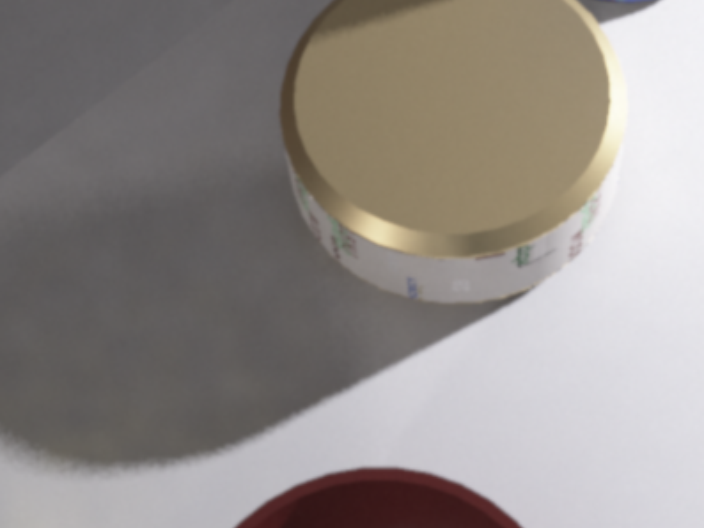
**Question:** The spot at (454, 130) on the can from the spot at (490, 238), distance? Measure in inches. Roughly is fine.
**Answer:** They're about 1 inch apart.

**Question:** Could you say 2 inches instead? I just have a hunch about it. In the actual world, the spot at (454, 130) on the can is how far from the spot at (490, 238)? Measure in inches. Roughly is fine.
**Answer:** The distance is about 1 inch.

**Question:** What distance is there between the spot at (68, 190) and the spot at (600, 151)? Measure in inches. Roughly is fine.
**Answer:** Around 6 inches, point to point.

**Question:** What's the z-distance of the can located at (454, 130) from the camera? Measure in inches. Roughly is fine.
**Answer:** The depth is 17 inches.

